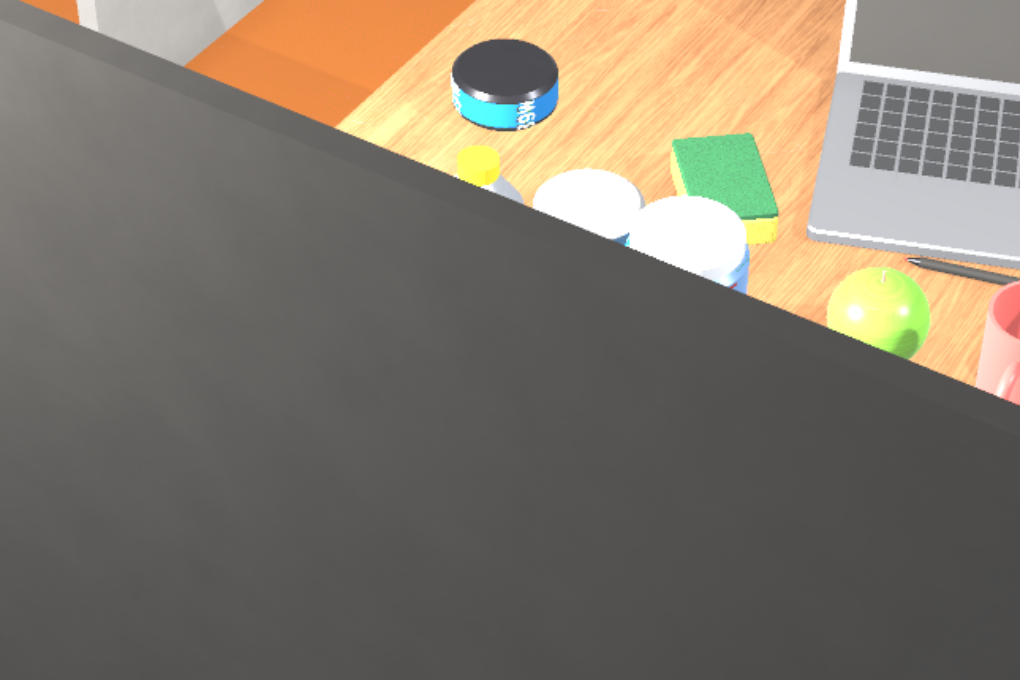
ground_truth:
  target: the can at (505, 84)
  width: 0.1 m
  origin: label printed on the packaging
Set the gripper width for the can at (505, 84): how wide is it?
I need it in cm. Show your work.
Physical span = 10.0 cm (as stated)
So the width is 10.0 cm.
